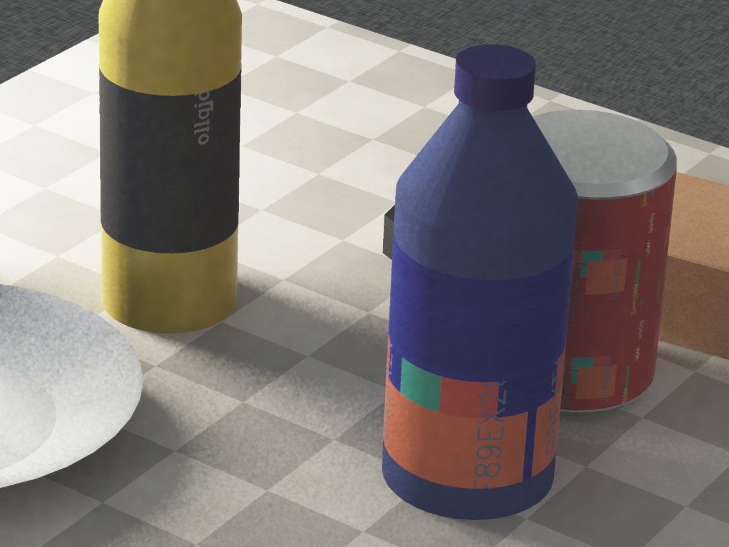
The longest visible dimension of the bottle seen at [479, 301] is 19cm.
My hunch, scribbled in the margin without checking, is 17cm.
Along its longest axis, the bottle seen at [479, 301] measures 19cm.
